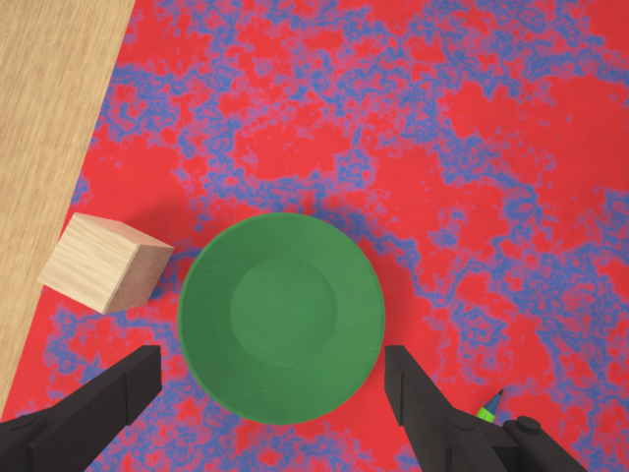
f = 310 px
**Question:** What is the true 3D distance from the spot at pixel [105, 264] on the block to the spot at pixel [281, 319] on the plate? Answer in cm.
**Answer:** 13.1

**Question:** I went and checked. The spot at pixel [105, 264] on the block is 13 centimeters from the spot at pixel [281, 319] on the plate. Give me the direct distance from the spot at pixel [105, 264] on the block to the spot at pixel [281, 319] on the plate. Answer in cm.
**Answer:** 13

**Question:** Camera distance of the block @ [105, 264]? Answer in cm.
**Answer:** 20.5

